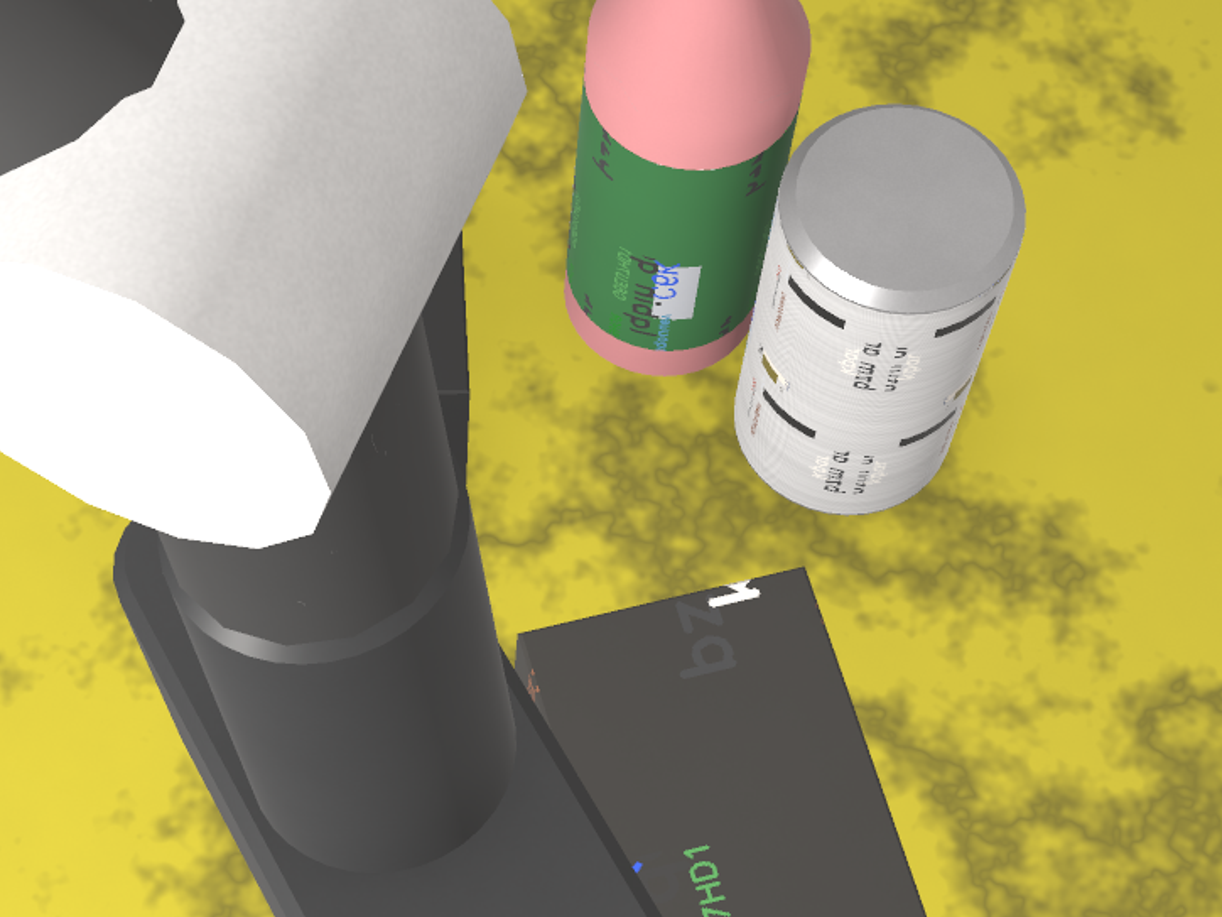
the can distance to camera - 75 cm
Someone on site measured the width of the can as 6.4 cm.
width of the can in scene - 6.4 cm
